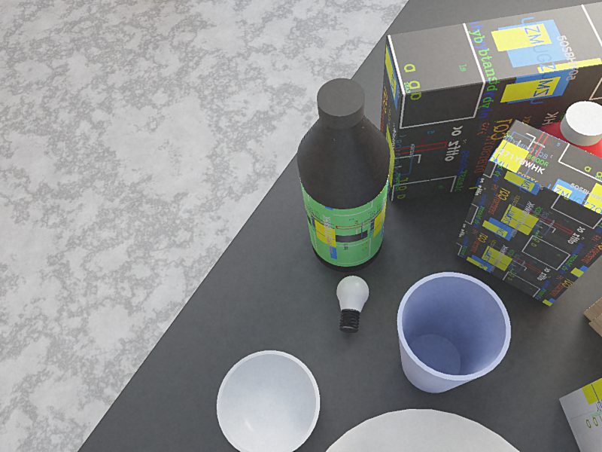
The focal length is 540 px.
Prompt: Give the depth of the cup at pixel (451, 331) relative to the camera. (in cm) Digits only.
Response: 45.4

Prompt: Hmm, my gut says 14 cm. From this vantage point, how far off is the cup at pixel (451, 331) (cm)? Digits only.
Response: 45.4

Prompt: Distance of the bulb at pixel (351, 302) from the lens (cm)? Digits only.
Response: 47.2

